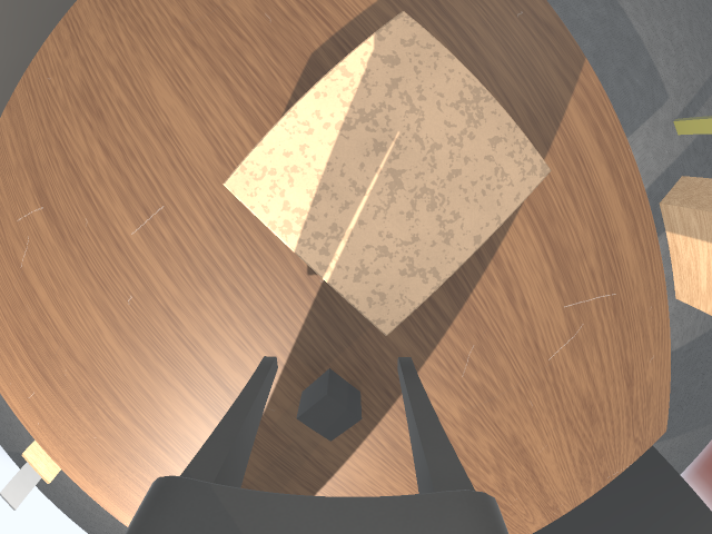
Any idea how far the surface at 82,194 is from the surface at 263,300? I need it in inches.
The direct distance between the surface at 82,194 and the surface at 263,300 works out to 6 in.

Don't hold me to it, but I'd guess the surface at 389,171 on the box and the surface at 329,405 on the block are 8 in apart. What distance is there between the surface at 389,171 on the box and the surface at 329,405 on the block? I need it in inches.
In the real scene, the surface at 389,171 on the box and the surface at 329,405 on the block are separated by 4.9 in, point to point.

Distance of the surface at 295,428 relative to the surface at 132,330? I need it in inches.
Measured in 3D, the distance from the surface at 132,330 to the surface at 295,428 is 5.3 in.

